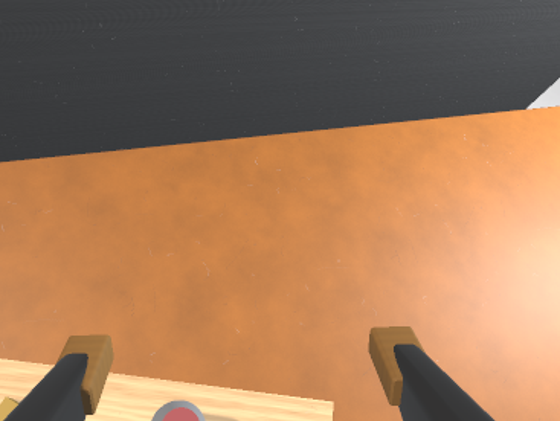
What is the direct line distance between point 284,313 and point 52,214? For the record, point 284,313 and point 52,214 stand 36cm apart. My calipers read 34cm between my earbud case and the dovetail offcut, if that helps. 36cm
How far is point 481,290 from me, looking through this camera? 77cm
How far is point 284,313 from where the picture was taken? 68cm
